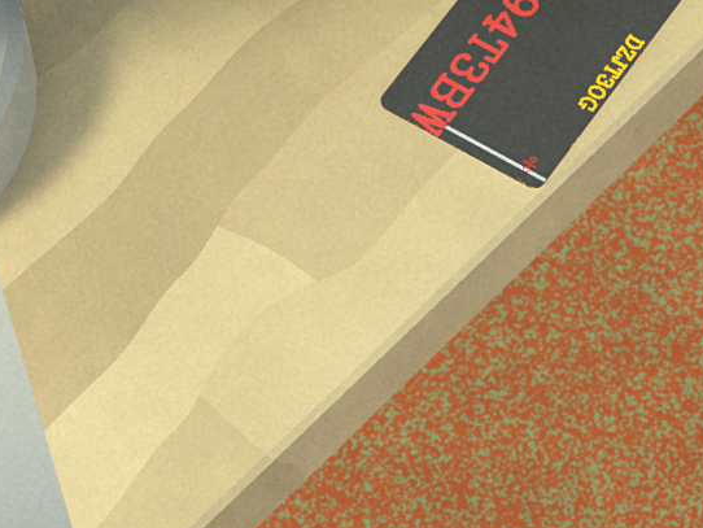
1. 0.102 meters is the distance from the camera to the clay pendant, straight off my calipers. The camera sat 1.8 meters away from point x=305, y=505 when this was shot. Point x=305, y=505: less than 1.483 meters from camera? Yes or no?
No.
